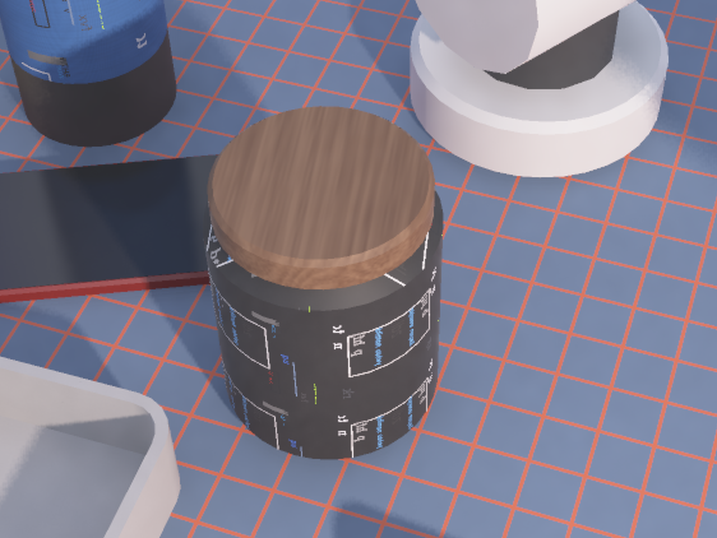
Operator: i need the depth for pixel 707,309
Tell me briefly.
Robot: 0.601 m.
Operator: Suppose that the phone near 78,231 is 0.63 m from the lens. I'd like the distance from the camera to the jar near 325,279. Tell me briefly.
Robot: Depth: 0.474 m.
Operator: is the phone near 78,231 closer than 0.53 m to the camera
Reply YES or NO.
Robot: NO
